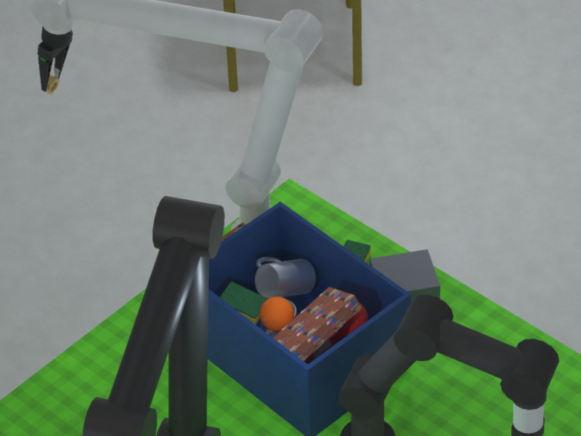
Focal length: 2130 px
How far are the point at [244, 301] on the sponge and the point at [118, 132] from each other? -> approximately 1.93 m
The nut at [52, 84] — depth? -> approximately 4.84 m
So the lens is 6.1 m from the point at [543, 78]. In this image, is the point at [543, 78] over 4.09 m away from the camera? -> yes
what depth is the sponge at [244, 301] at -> approximately 4.27 m
